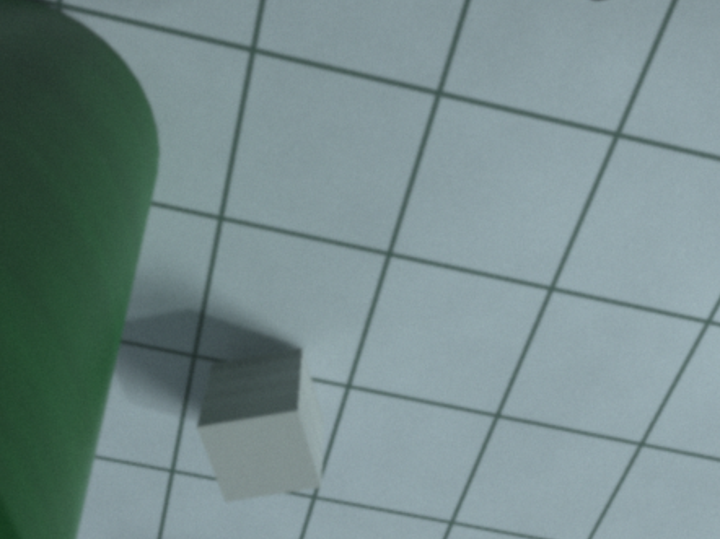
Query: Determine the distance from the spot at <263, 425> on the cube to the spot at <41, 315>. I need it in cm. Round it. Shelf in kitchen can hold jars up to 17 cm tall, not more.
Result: It comes to 9 cm.
